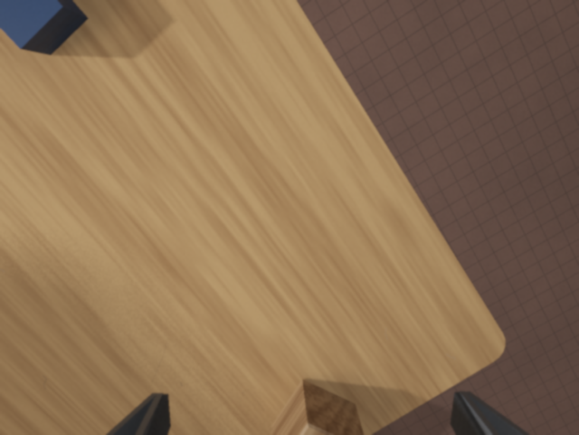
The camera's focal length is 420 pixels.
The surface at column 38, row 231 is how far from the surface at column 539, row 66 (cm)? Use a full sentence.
The direct distance between the surface at column 539, row 66 and the surface at column 38, row 231 works out to 31 centimetres.
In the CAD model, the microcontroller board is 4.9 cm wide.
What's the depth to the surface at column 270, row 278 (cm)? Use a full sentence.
The camera sees the surface at column 270, row 278 at a depth of 26.9 centimetres.
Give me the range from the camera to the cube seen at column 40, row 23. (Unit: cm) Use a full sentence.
The cube seen at column 40, row 23 has a depth from the camera of 19.7 centimetres.
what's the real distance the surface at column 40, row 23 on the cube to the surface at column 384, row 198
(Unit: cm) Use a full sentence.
Going straight from the surface at column 40, row 23 on the cube to the surface at column 384, row 198 covers 20.2 centimetres.
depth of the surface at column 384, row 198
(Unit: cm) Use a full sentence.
The camera sees the surface at column 384, row 198 at a depth of 25.8 centimetres.
